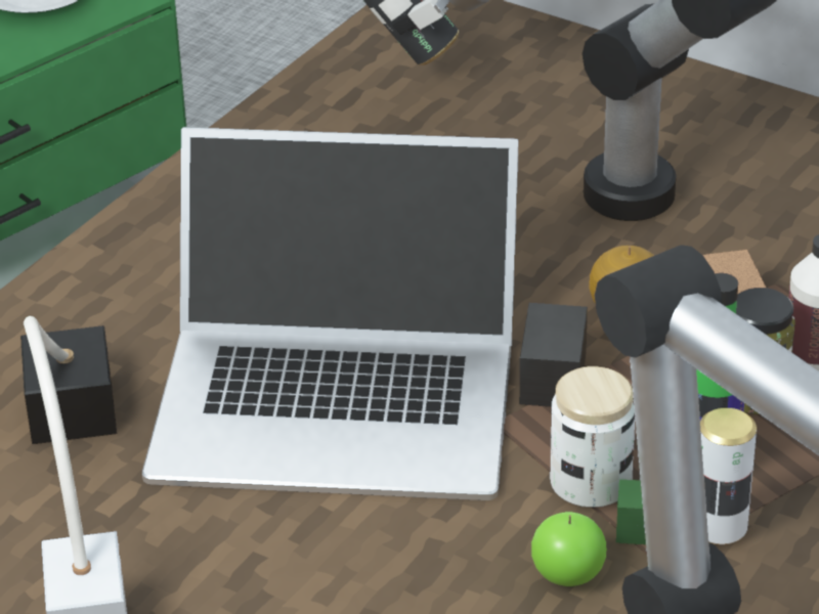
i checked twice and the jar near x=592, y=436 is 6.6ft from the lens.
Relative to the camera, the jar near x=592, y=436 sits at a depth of 6.6ft.
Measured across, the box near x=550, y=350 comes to 0.2ft.
